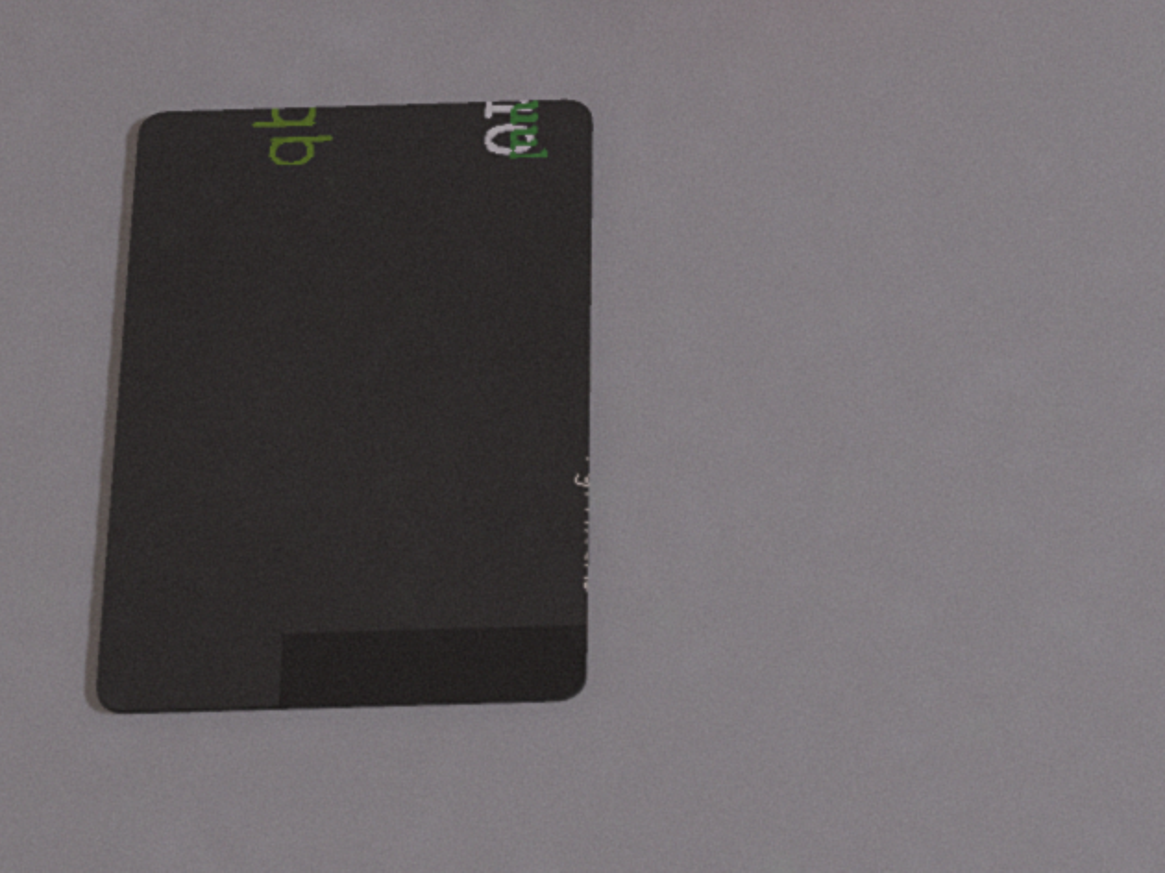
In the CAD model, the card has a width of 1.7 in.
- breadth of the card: 1.7 in.
